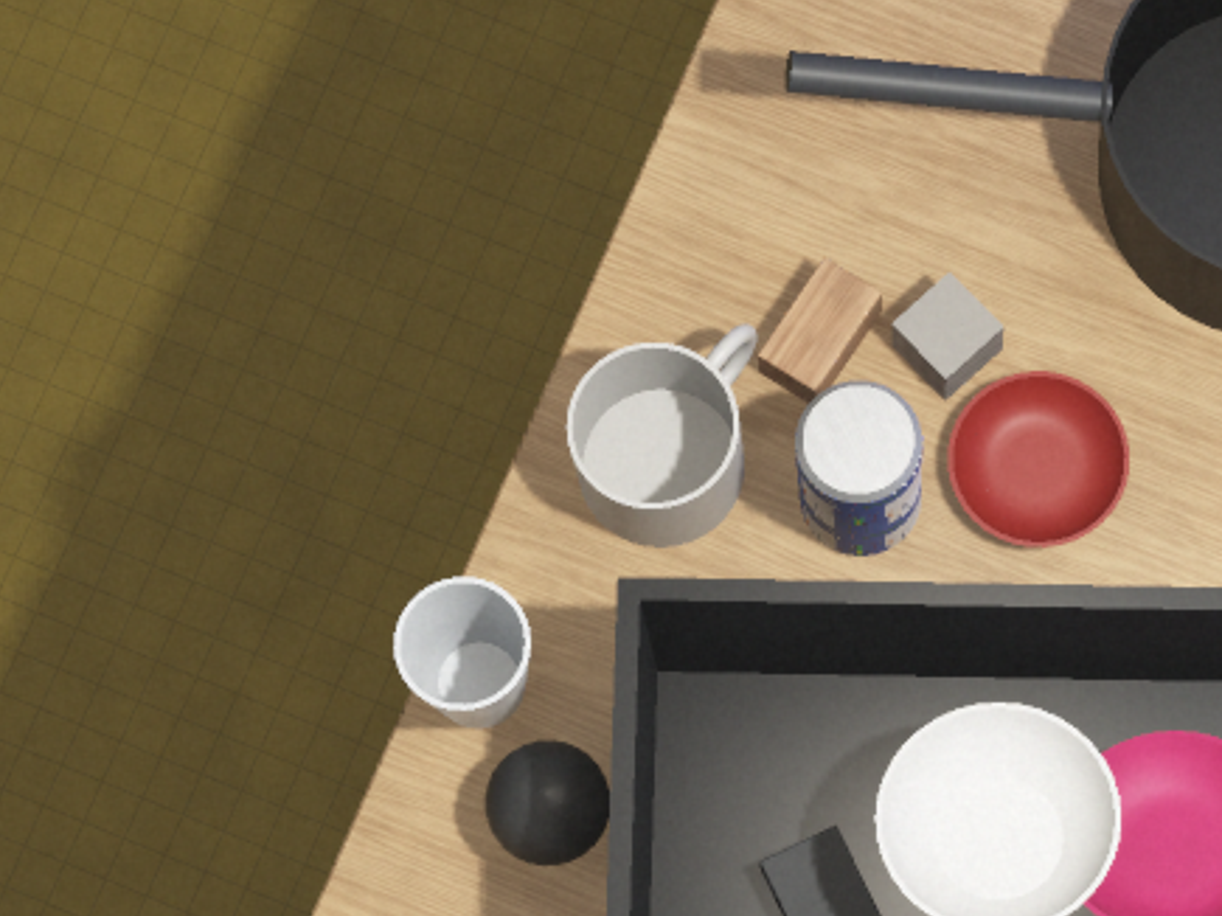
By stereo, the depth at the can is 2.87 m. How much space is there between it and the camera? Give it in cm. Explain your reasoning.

Distance from the camera ≈ 287.0 cm (as stated)
No estimate is needed, so the answer is 287.0 cm.
